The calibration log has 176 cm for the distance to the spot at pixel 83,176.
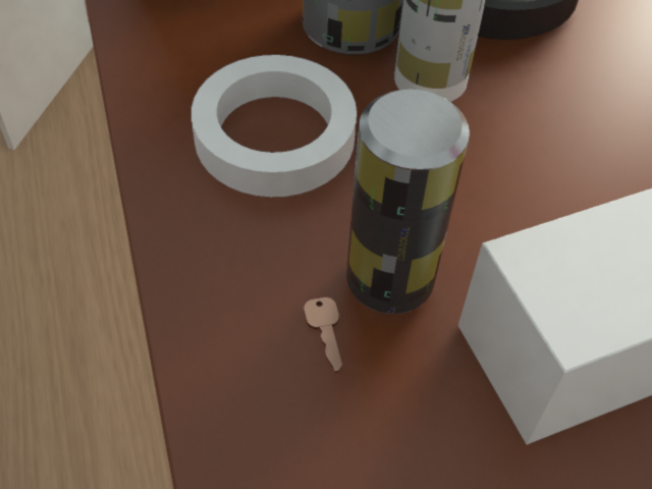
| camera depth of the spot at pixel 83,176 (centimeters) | 176 |
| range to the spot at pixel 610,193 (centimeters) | 56 |
